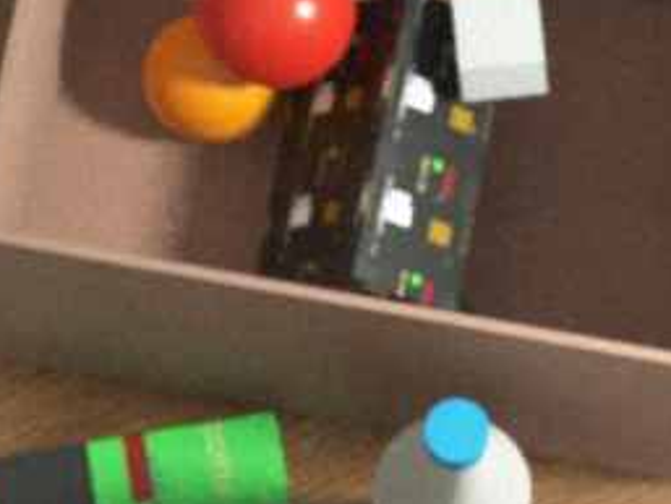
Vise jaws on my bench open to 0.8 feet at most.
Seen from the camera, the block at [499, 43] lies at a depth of 9.3 feet.
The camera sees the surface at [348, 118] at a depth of 9.4 feet.
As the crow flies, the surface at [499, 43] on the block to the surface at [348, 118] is 0.3 feet.
